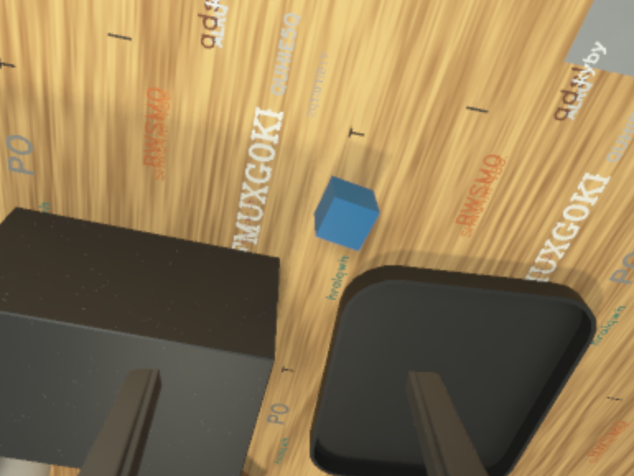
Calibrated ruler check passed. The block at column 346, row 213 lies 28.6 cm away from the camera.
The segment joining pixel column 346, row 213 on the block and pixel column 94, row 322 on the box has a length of 14.5 cm.
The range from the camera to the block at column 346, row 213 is 28.6 cm.
